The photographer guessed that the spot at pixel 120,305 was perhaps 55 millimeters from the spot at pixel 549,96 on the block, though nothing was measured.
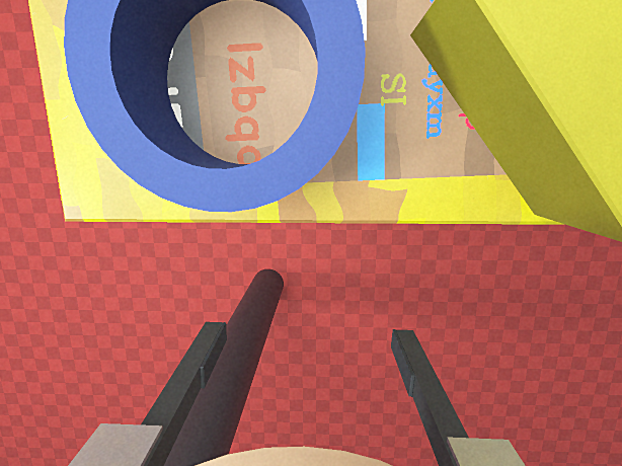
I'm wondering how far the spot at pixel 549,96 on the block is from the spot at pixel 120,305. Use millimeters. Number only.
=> 1201
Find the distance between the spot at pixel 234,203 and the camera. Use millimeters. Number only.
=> 142
